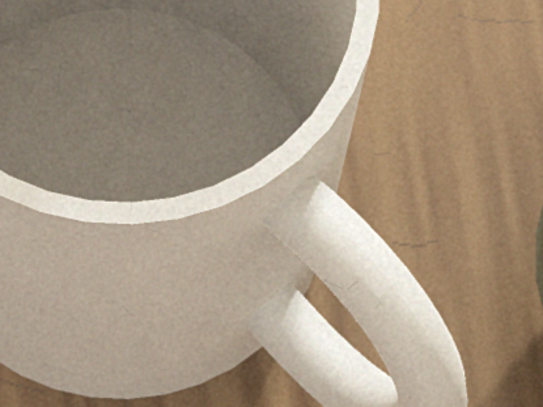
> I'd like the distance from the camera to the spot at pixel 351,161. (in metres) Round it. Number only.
0.47
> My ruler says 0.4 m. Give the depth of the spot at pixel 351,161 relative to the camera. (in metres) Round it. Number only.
0.4
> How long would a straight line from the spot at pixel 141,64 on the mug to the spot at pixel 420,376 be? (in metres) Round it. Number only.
0.09
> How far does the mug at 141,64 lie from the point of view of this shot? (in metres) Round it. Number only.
0.4
